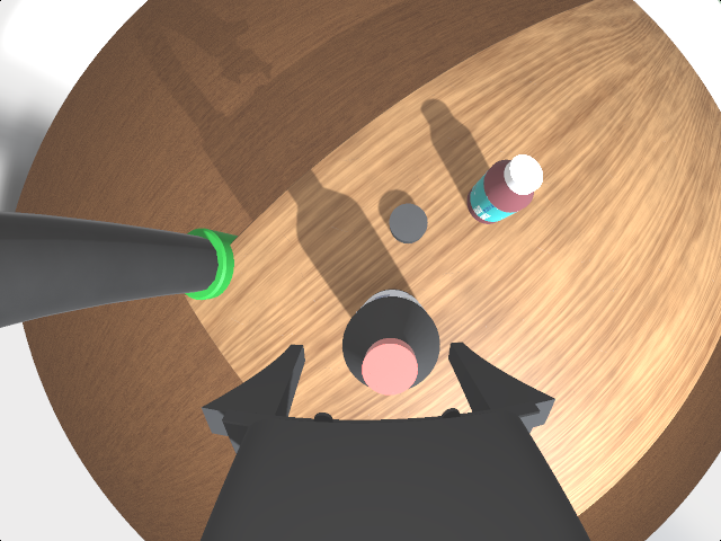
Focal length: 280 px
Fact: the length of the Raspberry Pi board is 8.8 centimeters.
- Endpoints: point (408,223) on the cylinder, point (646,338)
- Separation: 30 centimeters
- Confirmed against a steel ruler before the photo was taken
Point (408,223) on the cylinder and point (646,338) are 30 centimeters apart.
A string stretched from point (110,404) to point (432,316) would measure 196.2 centimeters.
